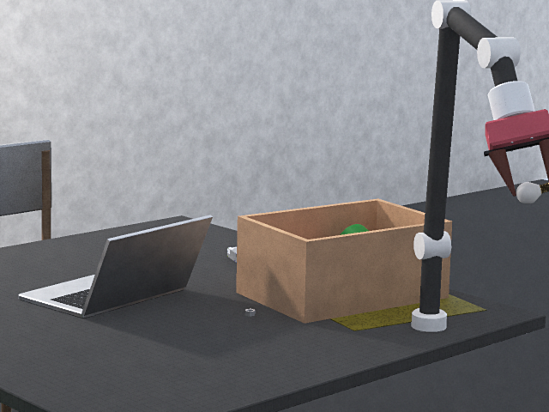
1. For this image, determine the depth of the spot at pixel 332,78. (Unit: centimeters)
697 centimetres
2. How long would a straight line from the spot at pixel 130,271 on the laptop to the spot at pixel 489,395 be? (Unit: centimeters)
204 centimetres
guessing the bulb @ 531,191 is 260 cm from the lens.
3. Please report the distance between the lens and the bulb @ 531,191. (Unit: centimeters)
244 centimetres
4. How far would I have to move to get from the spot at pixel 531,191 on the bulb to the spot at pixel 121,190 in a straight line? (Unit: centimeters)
394 centimetres
